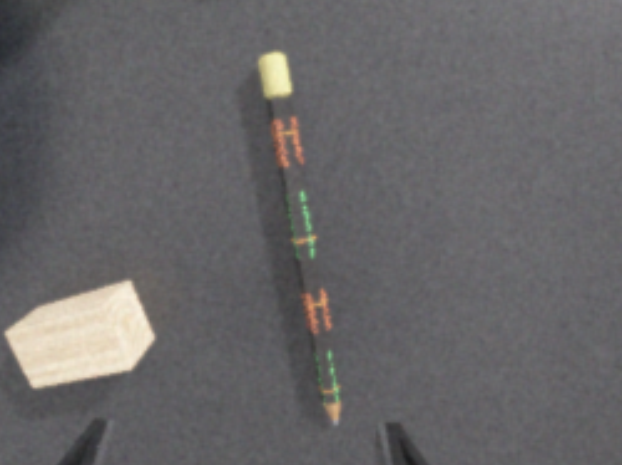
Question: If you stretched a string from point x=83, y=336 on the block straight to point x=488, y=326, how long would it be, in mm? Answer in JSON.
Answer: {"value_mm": 132}

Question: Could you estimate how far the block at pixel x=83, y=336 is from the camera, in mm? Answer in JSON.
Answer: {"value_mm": 138}

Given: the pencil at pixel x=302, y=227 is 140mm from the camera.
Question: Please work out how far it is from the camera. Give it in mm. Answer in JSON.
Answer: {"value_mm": 140}

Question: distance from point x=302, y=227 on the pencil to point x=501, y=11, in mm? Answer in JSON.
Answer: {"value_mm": 89}

